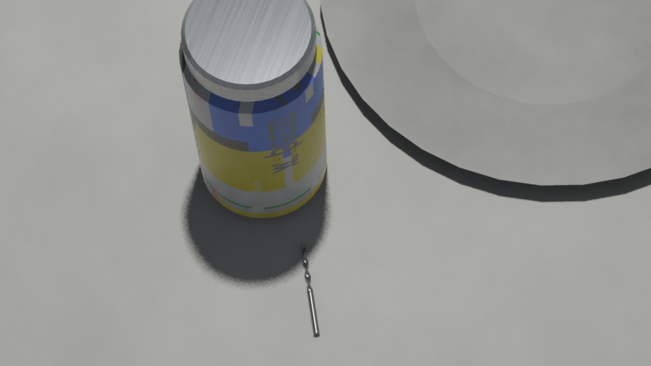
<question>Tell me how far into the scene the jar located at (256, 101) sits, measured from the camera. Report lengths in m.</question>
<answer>0.738 metres</answer>
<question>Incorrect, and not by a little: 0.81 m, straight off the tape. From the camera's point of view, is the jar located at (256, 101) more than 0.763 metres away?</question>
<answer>Yes</answer>
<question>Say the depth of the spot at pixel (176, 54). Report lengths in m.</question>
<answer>0.985 metres</answer>
